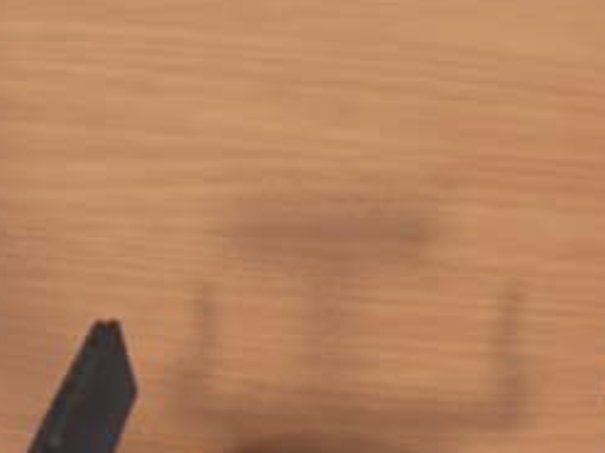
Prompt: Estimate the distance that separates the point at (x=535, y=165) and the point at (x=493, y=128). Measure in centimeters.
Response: ~1.9 centimetres.

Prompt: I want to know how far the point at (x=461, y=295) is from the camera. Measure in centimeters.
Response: ~23.5 centimetres.

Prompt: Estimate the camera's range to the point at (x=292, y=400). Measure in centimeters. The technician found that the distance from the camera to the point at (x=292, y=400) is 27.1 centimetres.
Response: 27.1 centimetres.

